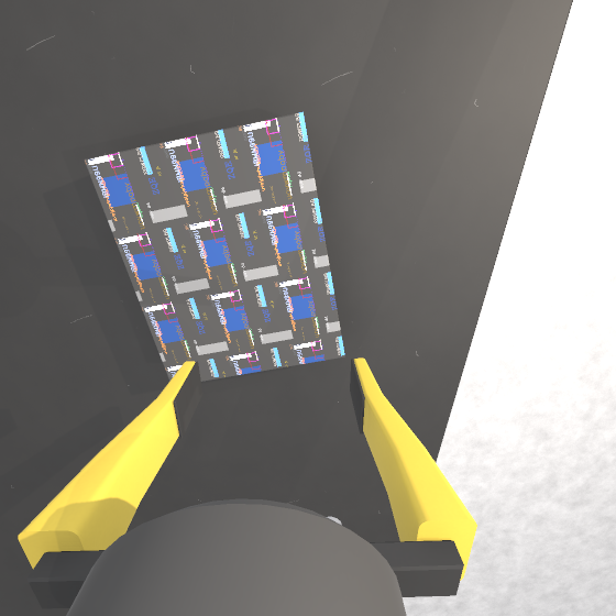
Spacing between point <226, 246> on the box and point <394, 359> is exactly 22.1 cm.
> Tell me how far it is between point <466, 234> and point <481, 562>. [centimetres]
It comes to 200.8 cm.
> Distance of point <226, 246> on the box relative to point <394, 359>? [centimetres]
Straight line: 22.1 cm.
